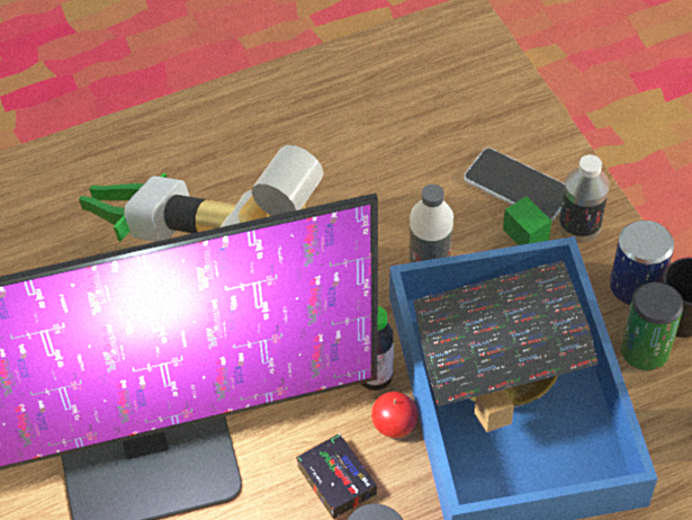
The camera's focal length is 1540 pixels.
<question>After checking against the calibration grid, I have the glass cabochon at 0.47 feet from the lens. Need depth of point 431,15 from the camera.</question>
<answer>Roughly 8.1 feet</answer>
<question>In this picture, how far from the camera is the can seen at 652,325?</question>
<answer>Roughly 6.5 feet</answer>
